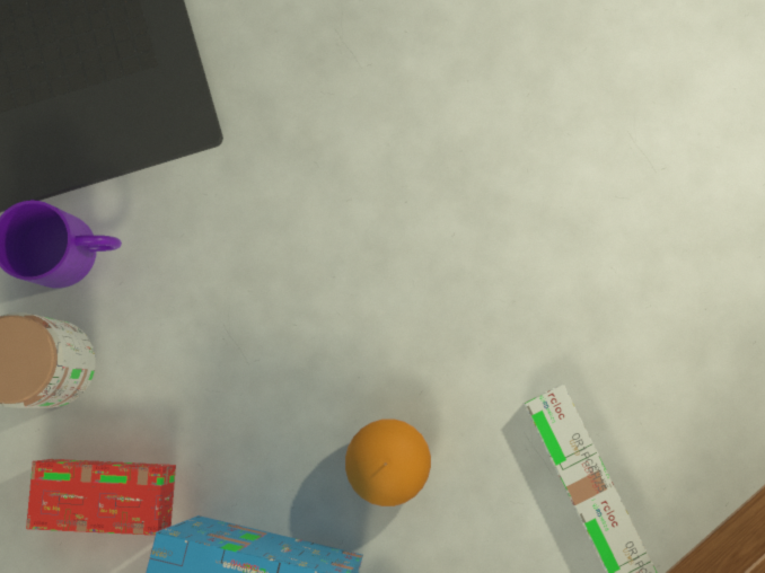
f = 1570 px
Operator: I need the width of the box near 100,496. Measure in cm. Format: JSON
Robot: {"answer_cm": 7}
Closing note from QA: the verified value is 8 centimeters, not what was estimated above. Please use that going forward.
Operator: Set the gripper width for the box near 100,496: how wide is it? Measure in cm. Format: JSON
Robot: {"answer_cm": 8}
